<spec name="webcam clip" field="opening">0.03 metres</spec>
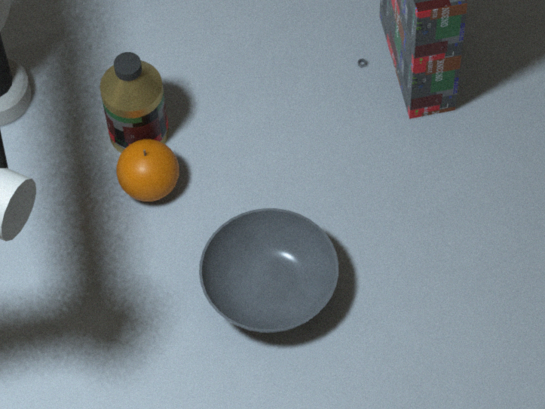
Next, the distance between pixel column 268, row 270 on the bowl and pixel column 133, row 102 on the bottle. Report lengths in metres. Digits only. 0.24
